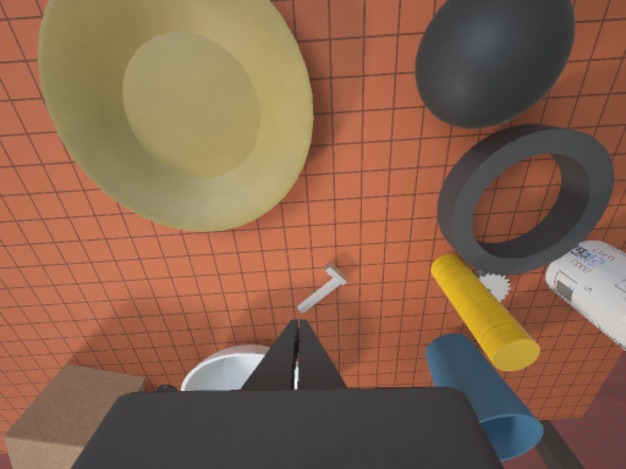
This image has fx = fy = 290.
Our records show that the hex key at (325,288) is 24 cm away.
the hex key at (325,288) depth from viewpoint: 24 cm
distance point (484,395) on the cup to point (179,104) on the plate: 29.3 cm
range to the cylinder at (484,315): 17.7 cm
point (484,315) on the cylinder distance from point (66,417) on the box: 34 cm
